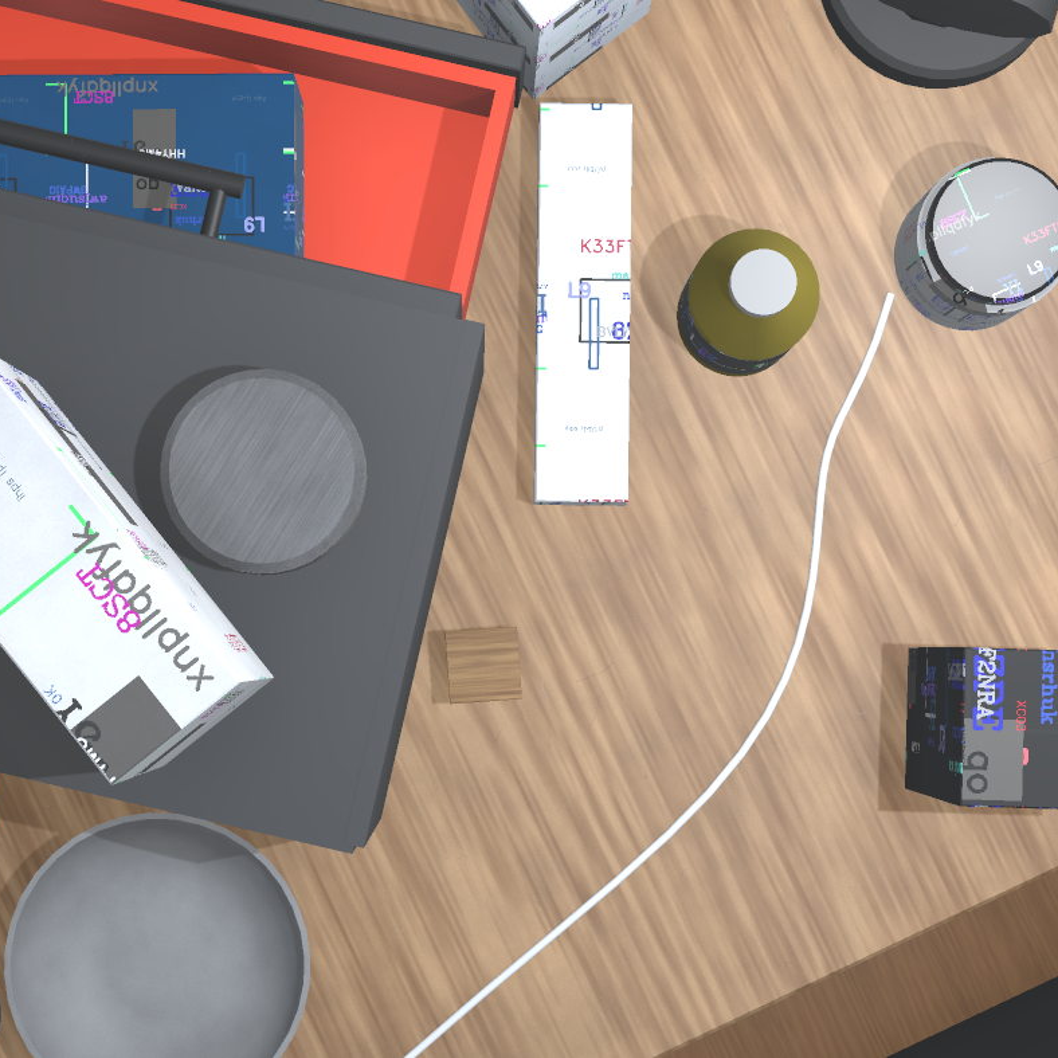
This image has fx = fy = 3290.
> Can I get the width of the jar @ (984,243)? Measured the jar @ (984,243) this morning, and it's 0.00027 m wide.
That 0.00027 m doesn't fit this picture. I'd estimate 0.07 m.
